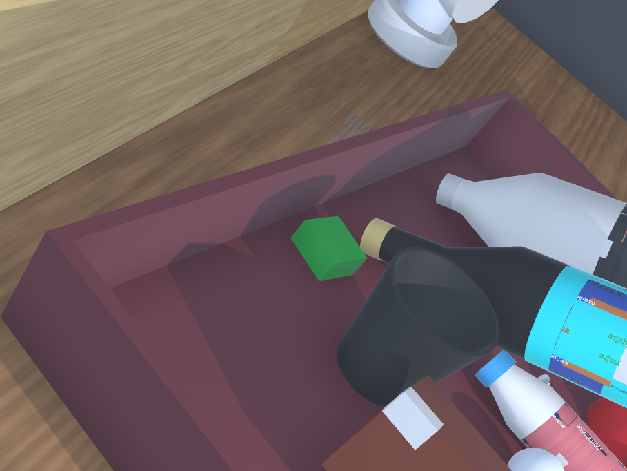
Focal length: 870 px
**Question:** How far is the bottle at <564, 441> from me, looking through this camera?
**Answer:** 62.3 centimetres.

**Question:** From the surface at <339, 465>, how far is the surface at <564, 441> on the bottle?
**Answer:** 21 centimetres.

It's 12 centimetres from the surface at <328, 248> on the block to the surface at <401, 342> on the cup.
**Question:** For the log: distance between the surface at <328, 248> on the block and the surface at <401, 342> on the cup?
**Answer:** 12 centimetres.

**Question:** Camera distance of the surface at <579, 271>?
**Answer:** 61.8 centimetres.

